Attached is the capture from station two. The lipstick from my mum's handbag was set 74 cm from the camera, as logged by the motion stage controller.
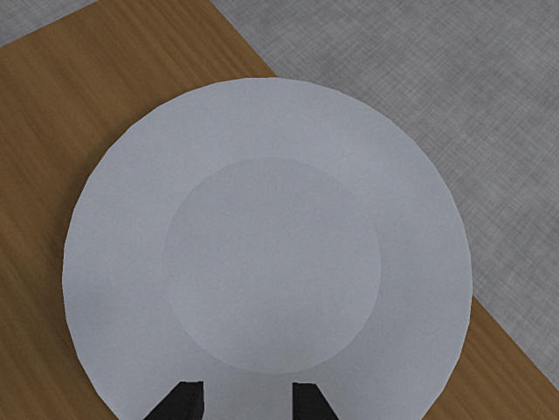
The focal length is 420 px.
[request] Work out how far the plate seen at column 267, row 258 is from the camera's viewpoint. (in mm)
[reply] 256 millimetres
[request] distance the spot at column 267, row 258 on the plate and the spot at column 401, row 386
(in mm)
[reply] 102 millimetres
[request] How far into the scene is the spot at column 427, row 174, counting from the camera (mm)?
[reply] 269 millimetres
